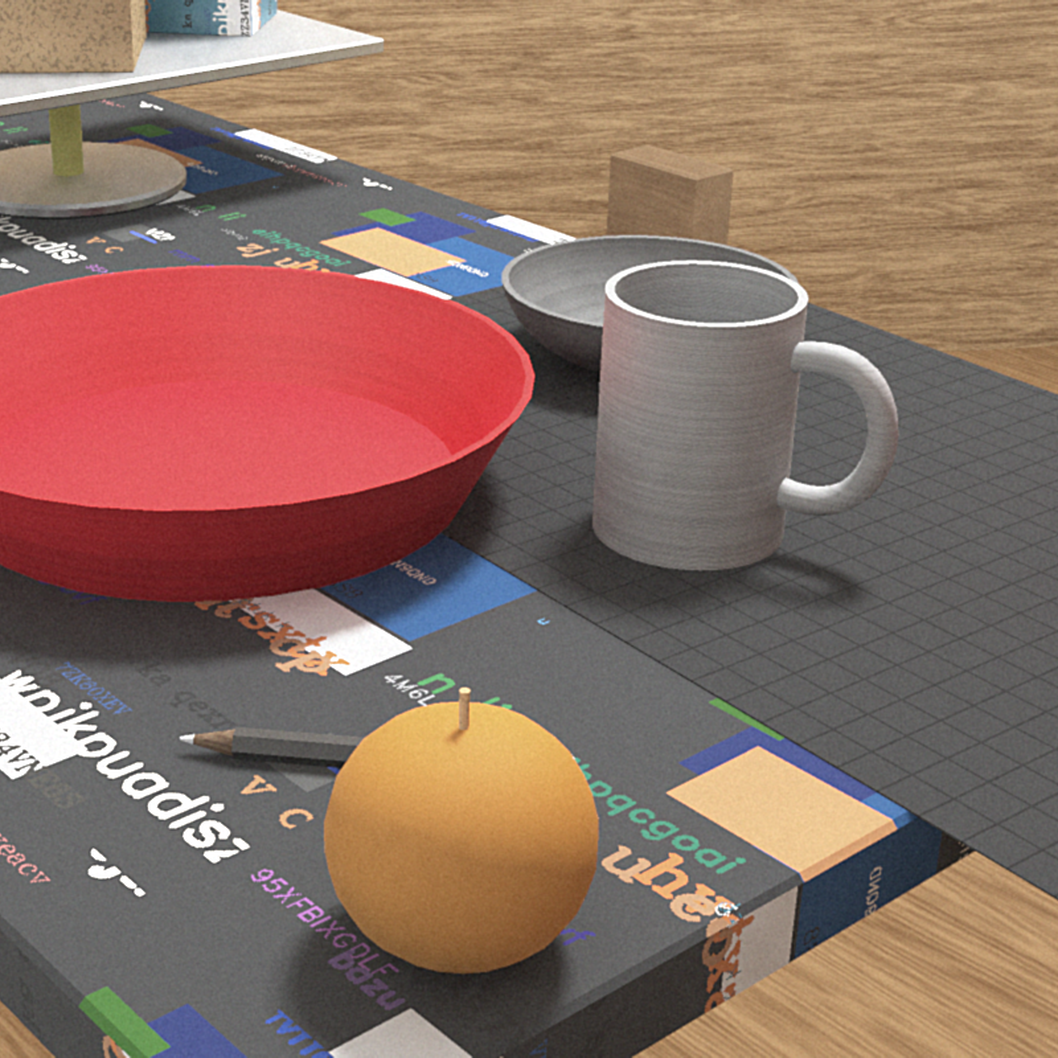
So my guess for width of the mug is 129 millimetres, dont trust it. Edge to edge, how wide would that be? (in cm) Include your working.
Depth ≈ 65.8 cm
Opposite edges: (599, 409), (896, 426)
Size in pixels = √((896 - 599)² + (426 - 409)²) = 297 px
Focal length ≈ 1970 px
Physical size = depth × size in pixels / focal length = 65.8 × 297 / 1970 = 9.9 cm
